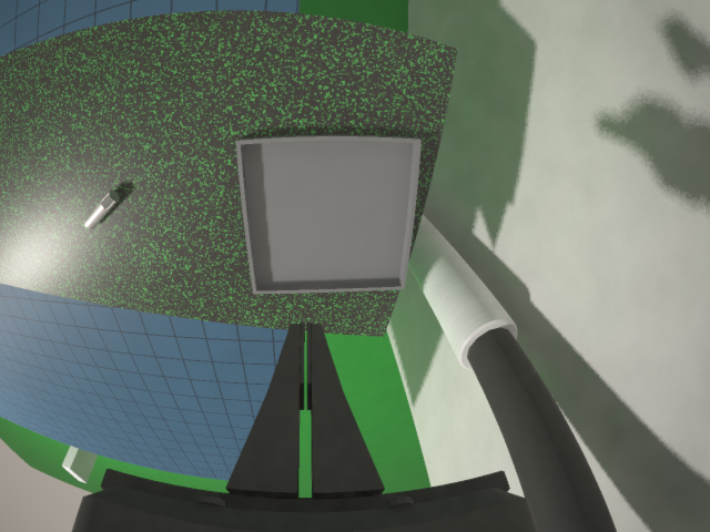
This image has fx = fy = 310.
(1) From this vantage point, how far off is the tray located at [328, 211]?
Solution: 0.274 meters
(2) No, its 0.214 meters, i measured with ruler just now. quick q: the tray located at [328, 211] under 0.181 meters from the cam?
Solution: No
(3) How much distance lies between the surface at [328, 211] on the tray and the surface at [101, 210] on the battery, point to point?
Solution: 0.173 meters
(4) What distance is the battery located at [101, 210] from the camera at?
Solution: 0.174 meters
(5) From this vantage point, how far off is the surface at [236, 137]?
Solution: 0.181 meters
